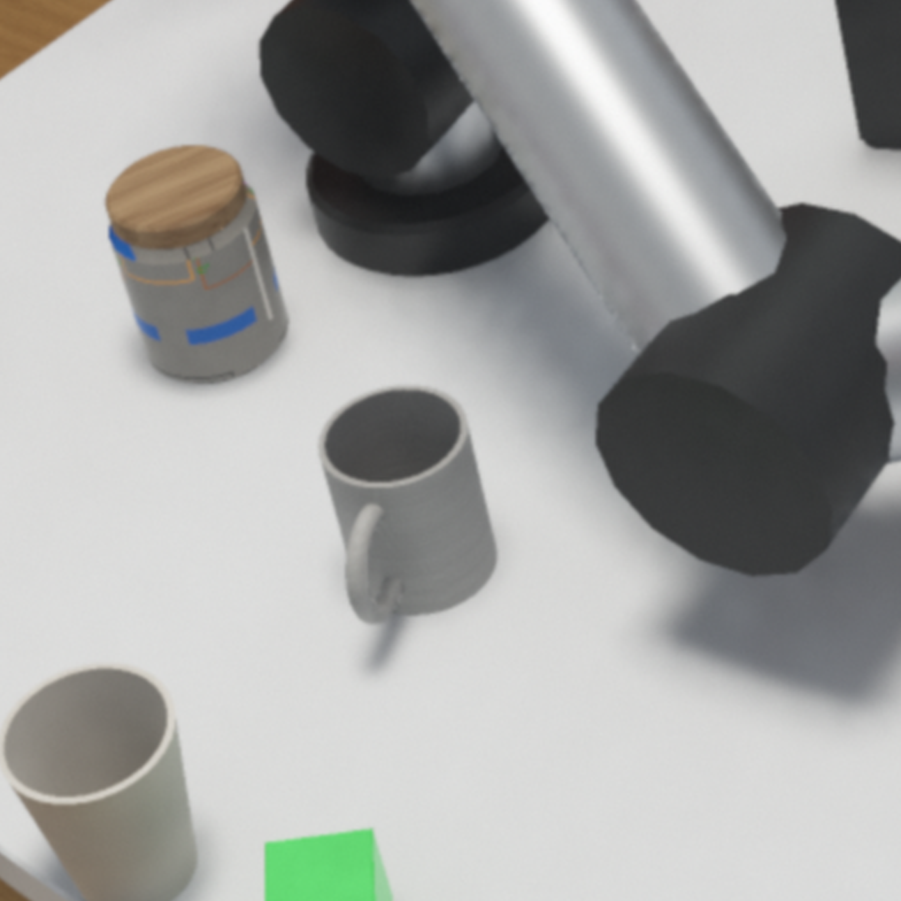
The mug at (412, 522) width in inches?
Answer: 2.6 inches
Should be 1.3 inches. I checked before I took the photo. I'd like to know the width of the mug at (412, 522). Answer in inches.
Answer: 1.3 inches
